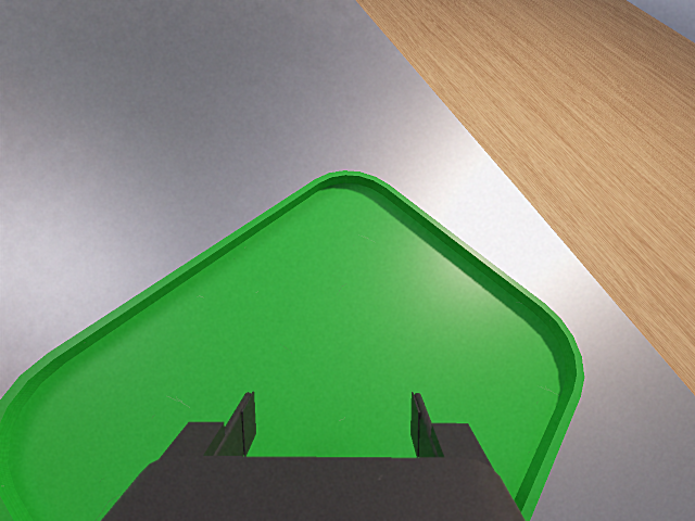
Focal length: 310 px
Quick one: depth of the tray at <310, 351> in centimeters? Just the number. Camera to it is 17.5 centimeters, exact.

17.5

